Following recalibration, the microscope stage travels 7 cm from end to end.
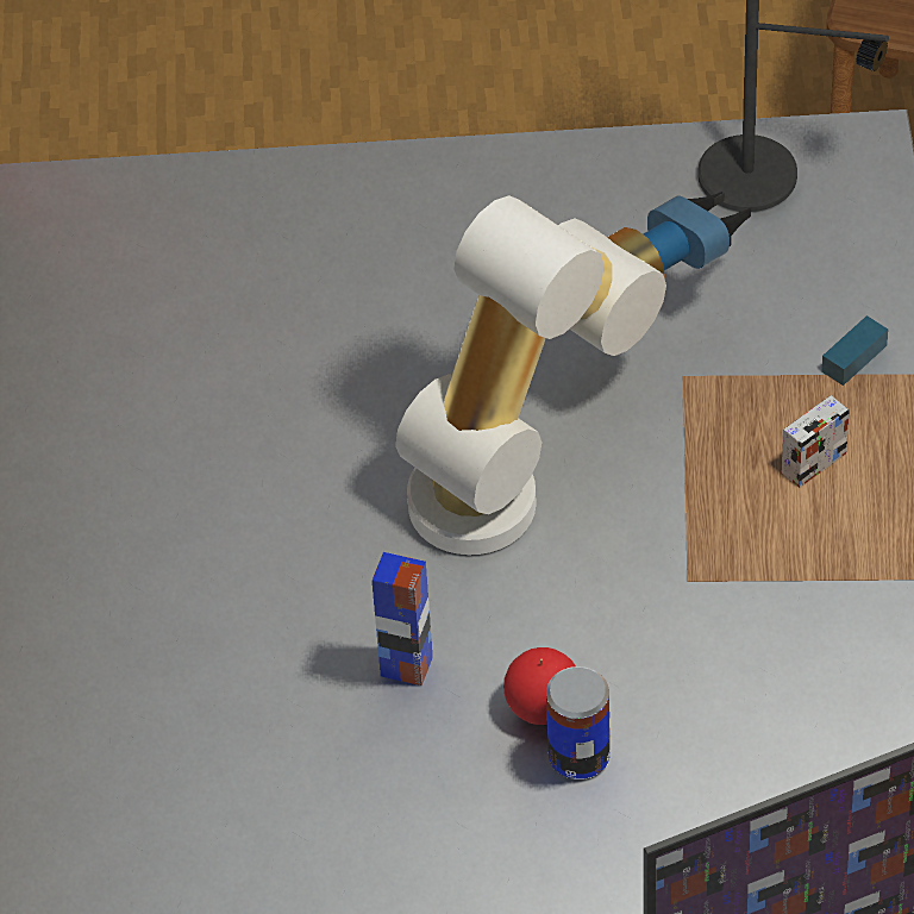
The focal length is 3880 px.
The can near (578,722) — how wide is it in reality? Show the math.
Depth ≈ 406.8 cm
Edges: (548, 723), (609, 722)
Size in the image = √((609 − 548)² + (723 − 722)²) = 61 px
True size = depth × size in the image ÷ focal length = 406.8 × 61 ÷ 3880 = 6.4 cm
